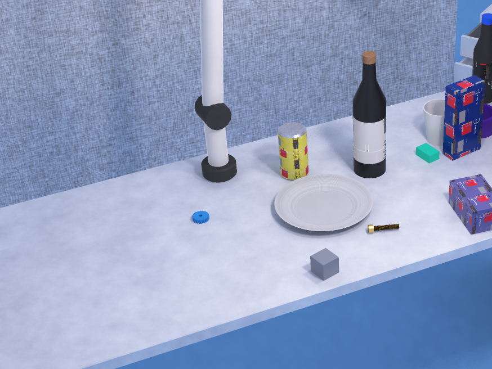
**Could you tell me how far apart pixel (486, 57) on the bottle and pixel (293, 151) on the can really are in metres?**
Pixel (486, 57) on the bottle and pixel (293, 151) on the can are 0.58m apart.

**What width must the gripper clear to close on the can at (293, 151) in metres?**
Width-wise, the can at (293, 151) comes in at 0.06m.

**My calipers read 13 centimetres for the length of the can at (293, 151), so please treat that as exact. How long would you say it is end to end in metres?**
The overall length of the can at (293, 151) works out to 0.13m.

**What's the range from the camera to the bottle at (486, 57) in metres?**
The camera is separated from the bottle at (486, 57) by 2.56m.

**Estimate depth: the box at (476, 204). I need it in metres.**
The distance from the camera to the box at (476, 204) is 2.21m.

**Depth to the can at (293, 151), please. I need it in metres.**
The range from the camera to the can at (293, 151) is 2.34m.

